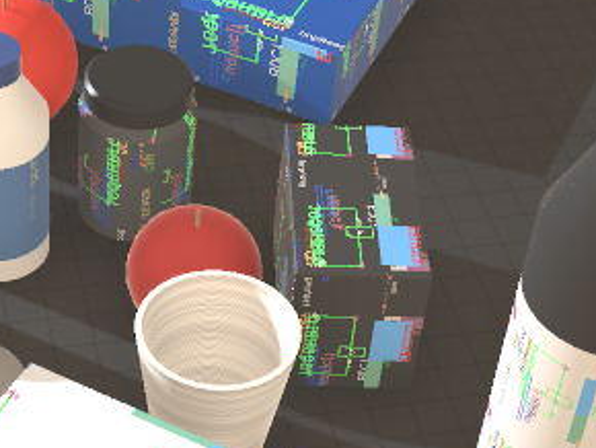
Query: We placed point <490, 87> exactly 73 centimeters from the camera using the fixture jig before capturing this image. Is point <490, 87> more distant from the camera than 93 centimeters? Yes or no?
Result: No.
